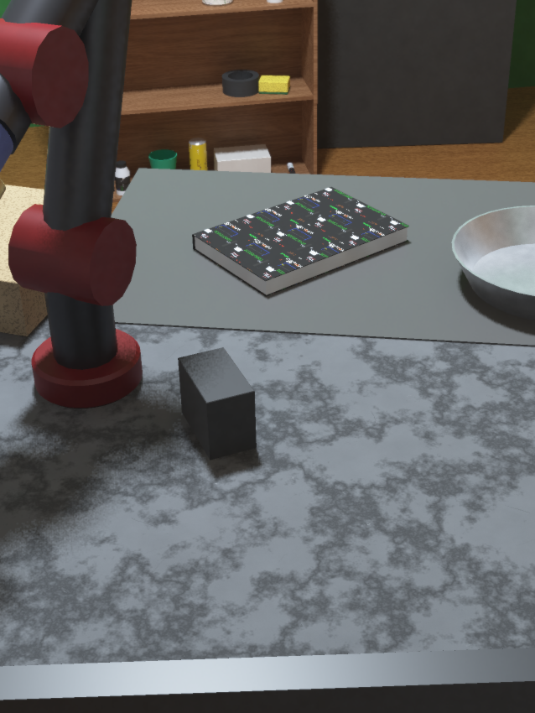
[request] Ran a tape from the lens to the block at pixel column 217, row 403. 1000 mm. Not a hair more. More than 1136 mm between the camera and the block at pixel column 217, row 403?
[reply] no
